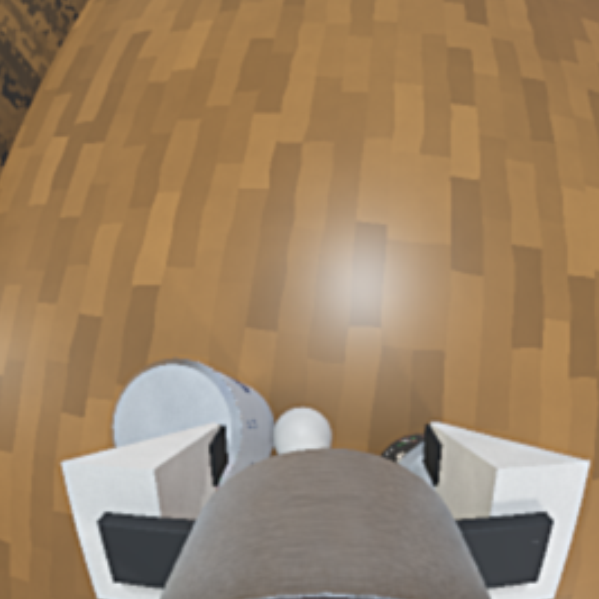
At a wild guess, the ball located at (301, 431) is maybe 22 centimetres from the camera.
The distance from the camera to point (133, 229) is 38 centimetres.
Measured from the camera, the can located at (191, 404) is 22 centimetres away.
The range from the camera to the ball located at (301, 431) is 28 centimetres.
